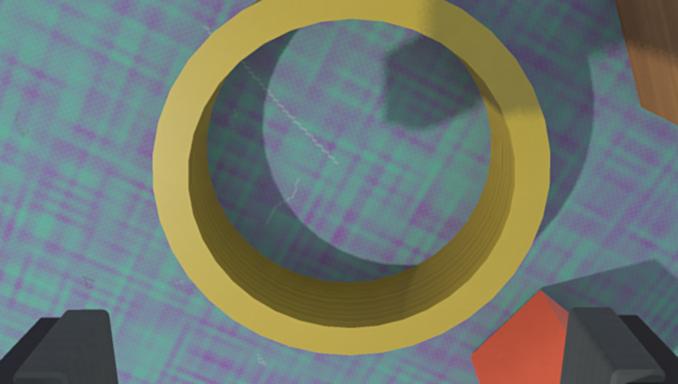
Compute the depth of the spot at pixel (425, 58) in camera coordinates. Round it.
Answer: 16cm.
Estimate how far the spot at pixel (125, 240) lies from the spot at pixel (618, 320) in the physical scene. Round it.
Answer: 13cm.
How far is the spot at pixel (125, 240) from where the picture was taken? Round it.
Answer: 18cm.
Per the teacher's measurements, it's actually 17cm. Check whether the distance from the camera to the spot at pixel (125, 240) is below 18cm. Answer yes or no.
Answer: Yes.
